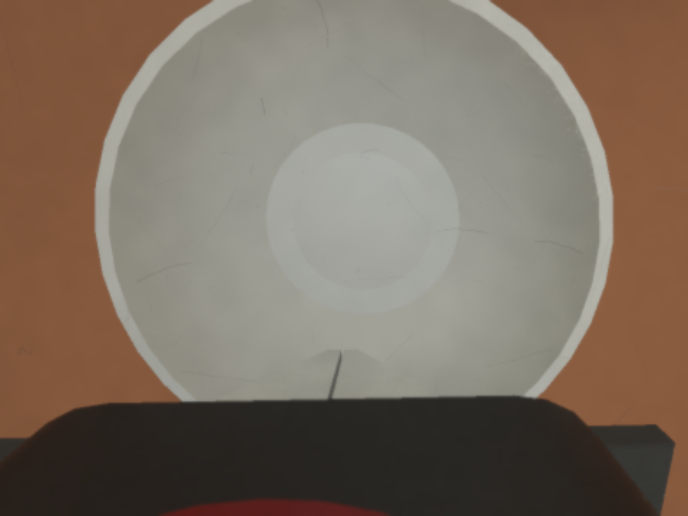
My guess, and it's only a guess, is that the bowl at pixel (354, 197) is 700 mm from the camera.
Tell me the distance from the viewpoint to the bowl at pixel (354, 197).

The bowl at pixel (354, 197) sits about 130 mm away.

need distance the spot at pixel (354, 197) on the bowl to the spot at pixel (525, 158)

Roughly 52 mm in a straight line.

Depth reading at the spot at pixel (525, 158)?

Depth: 103 mm.

